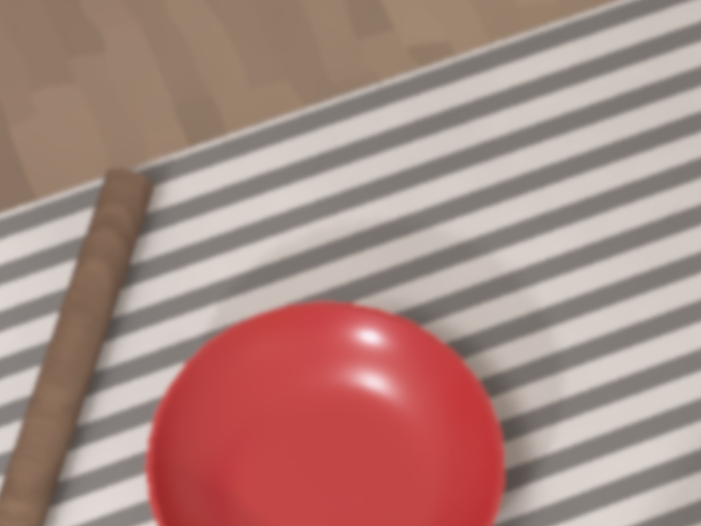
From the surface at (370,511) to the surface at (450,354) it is 8 cm.
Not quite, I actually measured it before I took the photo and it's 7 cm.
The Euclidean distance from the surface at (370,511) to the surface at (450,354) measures 7 cm.
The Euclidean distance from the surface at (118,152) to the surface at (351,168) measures 64 cm.
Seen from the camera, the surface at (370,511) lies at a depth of 119 cm.
